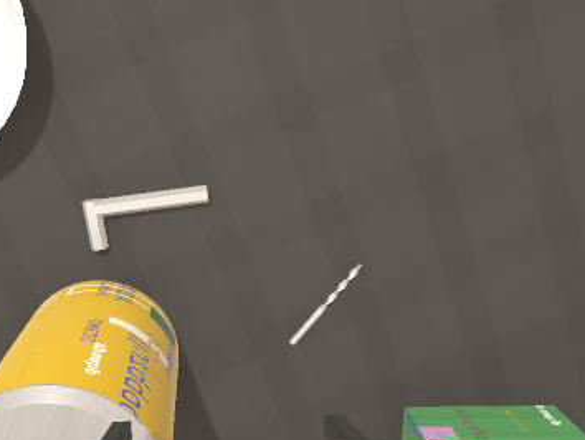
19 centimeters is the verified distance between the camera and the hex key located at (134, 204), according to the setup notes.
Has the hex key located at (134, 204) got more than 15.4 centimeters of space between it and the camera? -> Yes.
